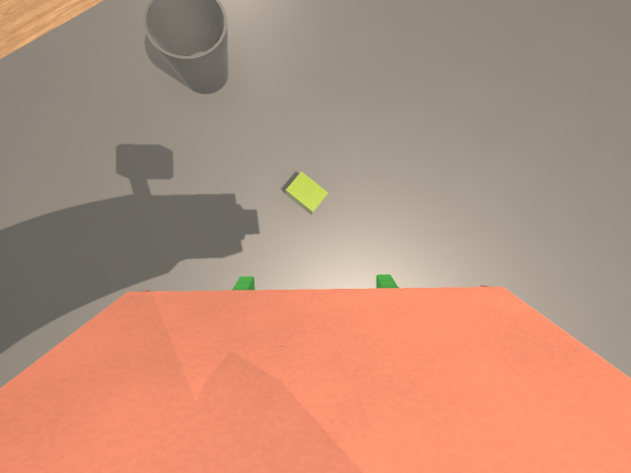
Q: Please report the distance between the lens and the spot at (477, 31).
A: 49.5 centimetres
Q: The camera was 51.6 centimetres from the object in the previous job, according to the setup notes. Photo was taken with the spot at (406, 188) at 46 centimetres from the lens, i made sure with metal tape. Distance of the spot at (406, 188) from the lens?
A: 46 centimetres
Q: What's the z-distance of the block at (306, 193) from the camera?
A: 42.2 centimetres
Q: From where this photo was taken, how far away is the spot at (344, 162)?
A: 45.6 centimetres
